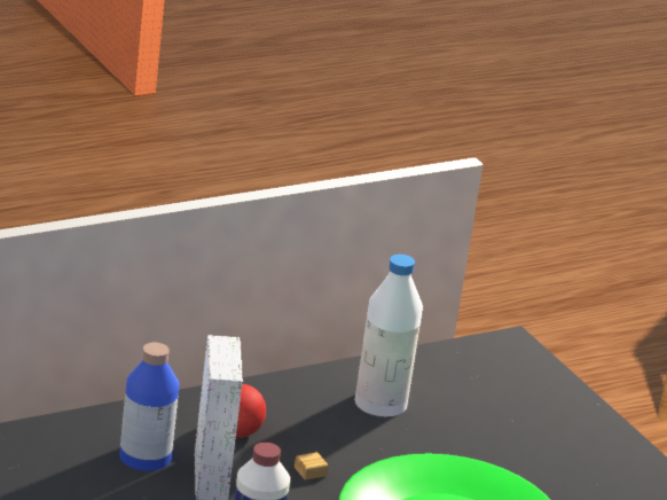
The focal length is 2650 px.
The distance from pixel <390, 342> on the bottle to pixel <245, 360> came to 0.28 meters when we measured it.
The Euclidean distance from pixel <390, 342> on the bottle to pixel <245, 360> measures 0.28 meters.
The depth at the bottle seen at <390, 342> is 2.57 meters.
